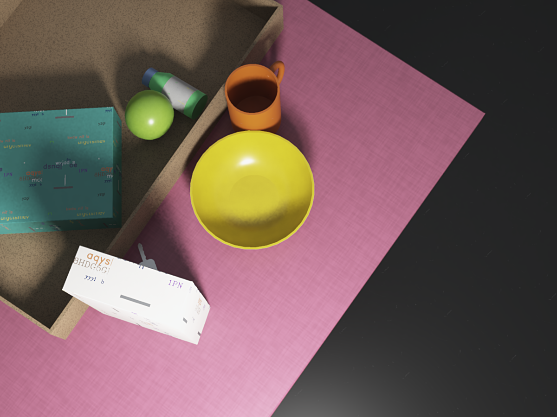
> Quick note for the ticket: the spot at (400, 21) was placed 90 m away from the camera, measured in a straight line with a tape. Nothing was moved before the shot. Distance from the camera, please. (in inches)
That 90 m doesn't fit this picture. I'd estimate 90 inches.
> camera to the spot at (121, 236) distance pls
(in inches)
45.8 inches
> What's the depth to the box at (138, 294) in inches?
38.9 inches
